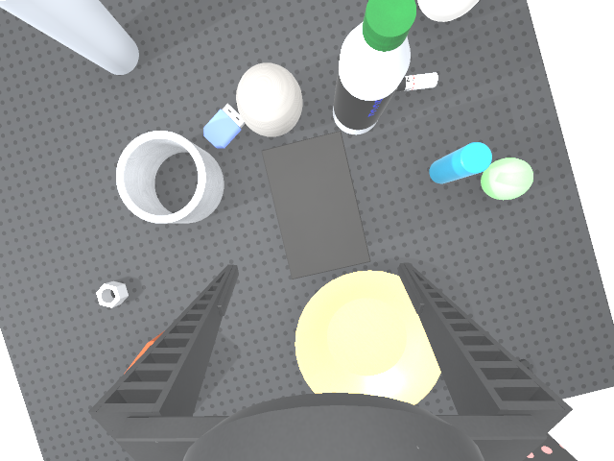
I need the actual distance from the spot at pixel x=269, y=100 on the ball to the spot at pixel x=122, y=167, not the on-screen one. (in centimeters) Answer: 16.1
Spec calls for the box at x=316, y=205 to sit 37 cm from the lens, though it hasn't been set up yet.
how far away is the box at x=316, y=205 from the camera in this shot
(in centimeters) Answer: 19.3
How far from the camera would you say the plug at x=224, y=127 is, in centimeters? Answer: 28.2
